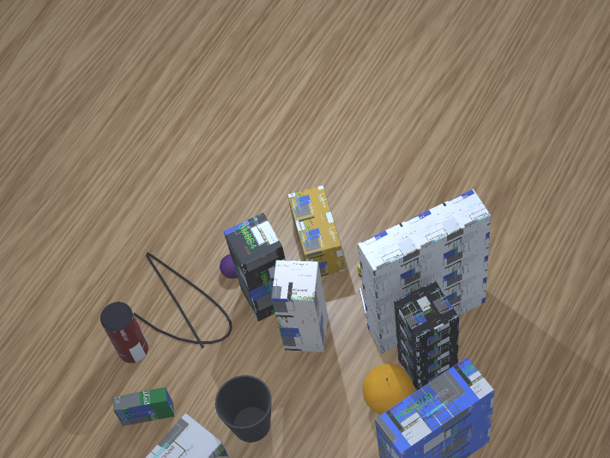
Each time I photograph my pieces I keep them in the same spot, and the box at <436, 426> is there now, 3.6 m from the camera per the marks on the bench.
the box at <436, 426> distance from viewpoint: 3.6 m
